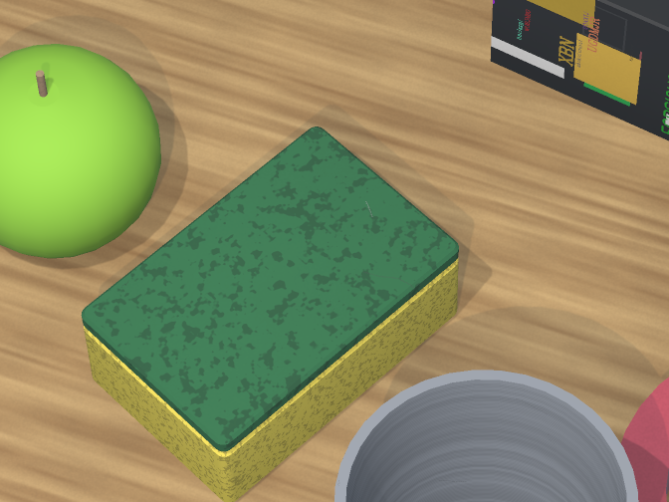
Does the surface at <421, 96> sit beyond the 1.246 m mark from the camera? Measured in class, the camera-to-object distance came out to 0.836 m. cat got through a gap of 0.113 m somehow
no
